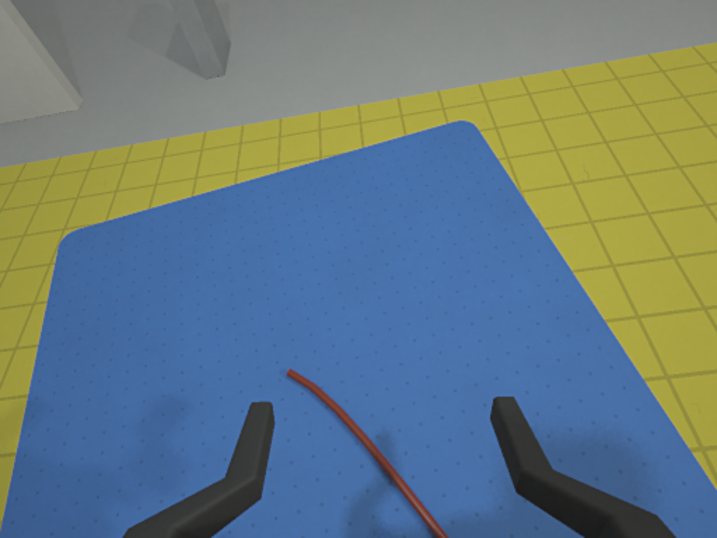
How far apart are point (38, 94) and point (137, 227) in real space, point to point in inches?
81.1 in

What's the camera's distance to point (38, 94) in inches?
75.5 in

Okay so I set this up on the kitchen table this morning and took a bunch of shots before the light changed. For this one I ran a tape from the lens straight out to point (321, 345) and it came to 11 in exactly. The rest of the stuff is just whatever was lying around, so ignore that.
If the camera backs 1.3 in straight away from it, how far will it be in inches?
12.3 in

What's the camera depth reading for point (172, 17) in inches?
92.7 in

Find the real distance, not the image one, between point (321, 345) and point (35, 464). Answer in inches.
7 in

